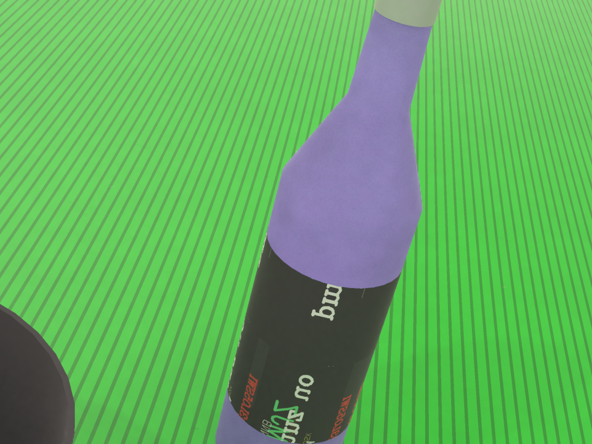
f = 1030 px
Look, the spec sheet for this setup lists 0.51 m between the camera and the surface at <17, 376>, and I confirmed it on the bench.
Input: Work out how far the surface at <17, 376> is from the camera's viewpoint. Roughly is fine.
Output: 0.51 m.
